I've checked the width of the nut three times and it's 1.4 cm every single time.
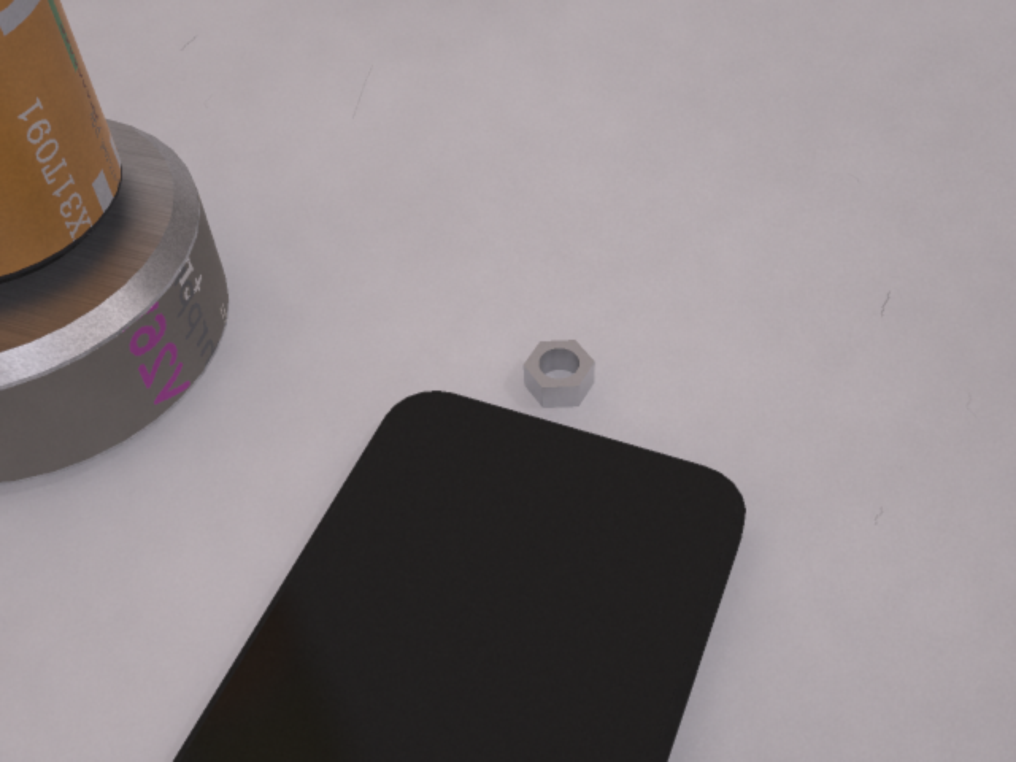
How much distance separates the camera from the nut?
approximately 23.5 cm
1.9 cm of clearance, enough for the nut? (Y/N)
Y
